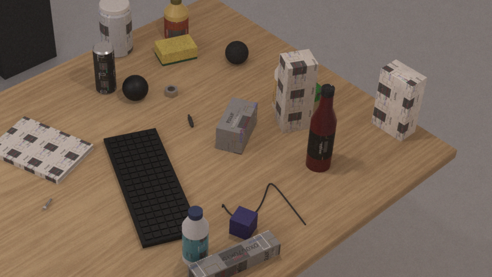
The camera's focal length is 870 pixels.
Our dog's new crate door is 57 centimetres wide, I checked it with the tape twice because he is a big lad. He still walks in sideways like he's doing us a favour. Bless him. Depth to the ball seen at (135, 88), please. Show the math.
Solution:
Actual span ≈ 6.5 cm
Opposite edges: (124, 95), (145, 80)
Span in the image = √((145 - 124)² + (95 - 80)²) = 26 px
Depth = focal length · actual span / span in the image = 870 · 6.5 / 26 = 217.5 cm
